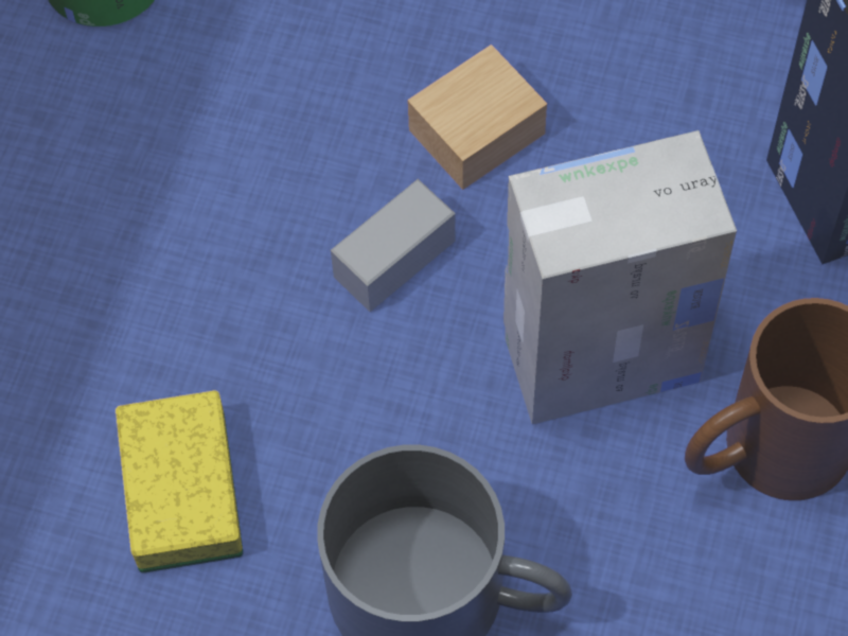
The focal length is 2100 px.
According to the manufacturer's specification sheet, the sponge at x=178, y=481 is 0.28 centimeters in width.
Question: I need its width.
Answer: 0.28 centimeters can't be right. It looks like about 6 centimeters.

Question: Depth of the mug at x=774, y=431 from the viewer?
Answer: Around 105 centimeters.

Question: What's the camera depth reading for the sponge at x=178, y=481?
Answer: About 110 centimeters from the camera.

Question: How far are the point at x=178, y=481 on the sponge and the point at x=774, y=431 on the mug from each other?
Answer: roughly 31 centimeters

